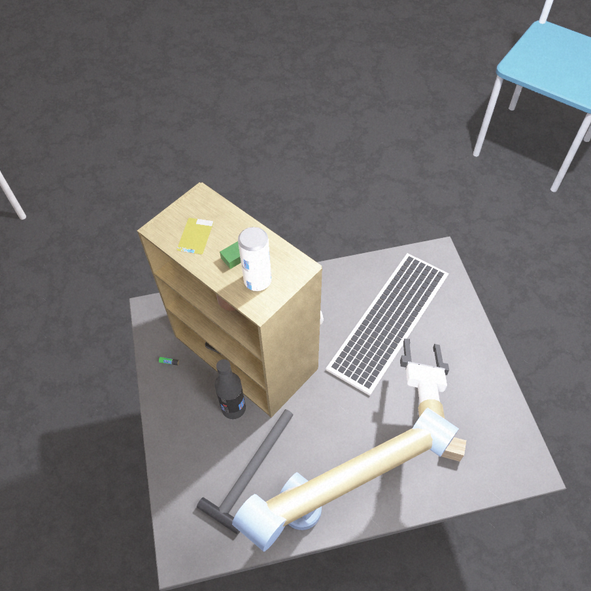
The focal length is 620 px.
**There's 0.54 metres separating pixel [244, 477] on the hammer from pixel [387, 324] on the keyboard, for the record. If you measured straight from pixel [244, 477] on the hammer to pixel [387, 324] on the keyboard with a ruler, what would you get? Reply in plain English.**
A string stretched from pixel [244, 477] on the hammer to pixel [387, 324] on the keyboard would measure 0.54 metres.

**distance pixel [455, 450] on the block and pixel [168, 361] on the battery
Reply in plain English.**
Between pixel [455, 450] on the block and pixel [168, 361] on the battery, the distance is 0.733 metres.

